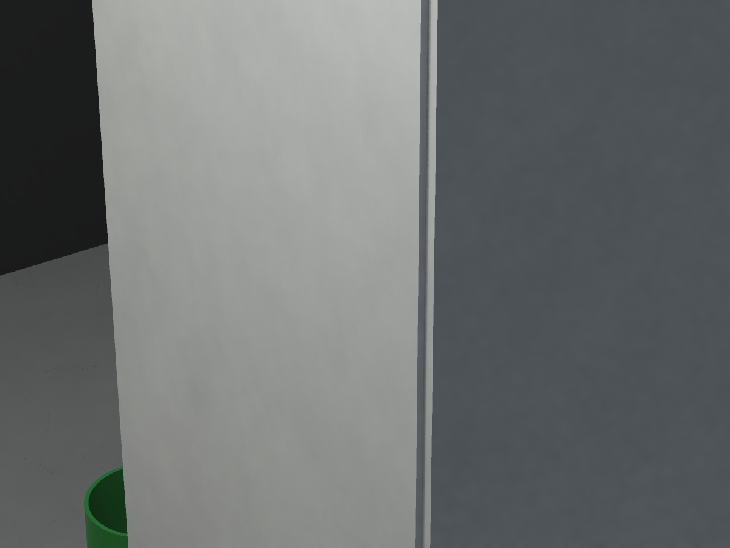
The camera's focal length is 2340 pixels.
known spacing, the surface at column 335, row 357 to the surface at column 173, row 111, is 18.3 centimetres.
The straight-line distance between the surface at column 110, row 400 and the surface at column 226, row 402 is 60.2 centimetres.
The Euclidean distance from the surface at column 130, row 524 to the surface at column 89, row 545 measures 12.8 centimetres.
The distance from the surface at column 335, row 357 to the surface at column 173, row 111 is 18.3 centimetres.
